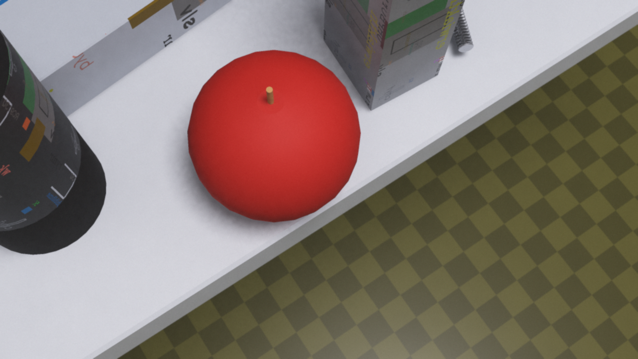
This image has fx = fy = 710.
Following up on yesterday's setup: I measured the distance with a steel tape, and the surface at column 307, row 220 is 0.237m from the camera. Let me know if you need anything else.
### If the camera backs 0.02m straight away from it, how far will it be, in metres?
It works out to 0.257m.

